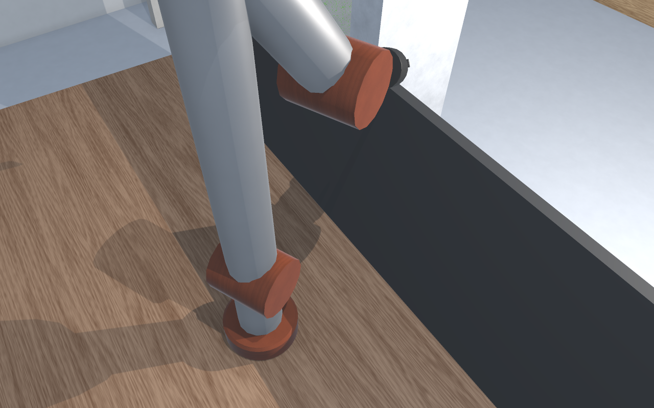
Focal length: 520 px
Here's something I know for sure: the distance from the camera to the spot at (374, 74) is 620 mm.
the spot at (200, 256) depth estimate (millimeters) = 1063
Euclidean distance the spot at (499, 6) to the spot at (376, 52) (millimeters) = 3730
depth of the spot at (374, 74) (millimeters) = 620
